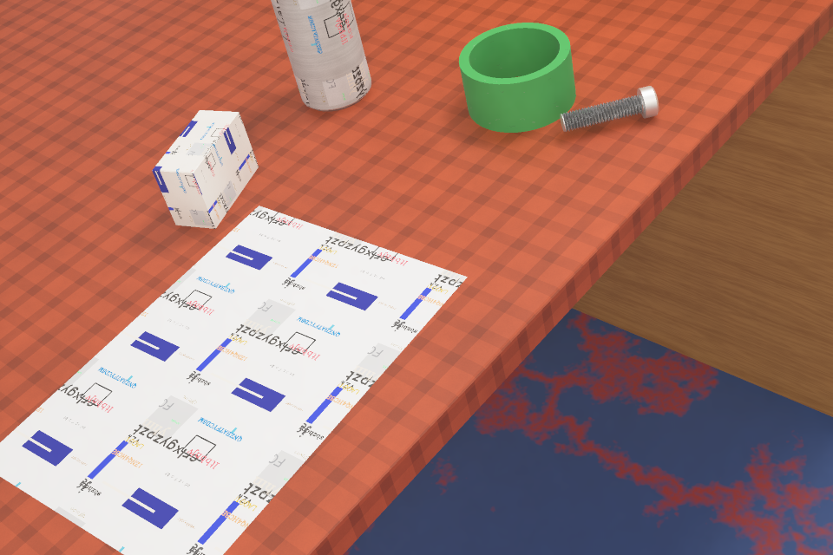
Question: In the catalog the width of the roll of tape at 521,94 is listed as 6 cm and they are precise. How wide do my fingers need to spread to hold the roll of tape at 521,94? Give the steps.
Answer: Physical size = 6.0 cm, as given
So the width is 6.0 cm.
